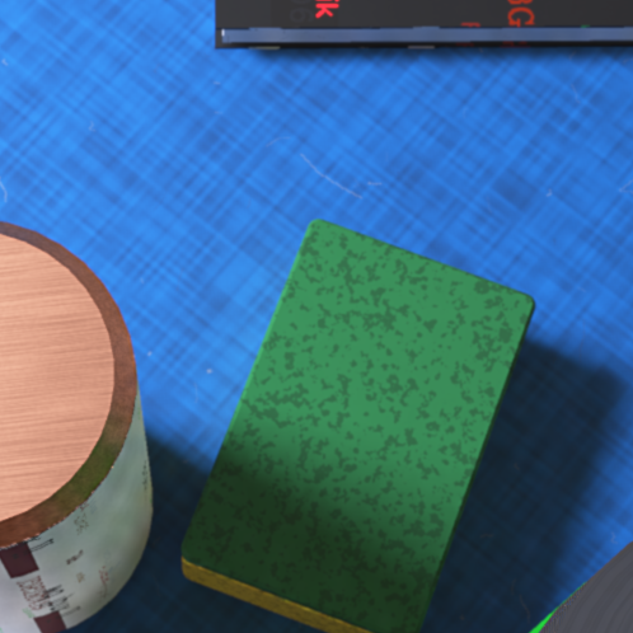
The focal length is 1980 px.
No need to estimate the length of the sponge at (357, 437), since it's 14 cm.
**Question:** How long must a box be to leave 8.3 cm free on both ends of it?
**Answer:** 30.6 cm.

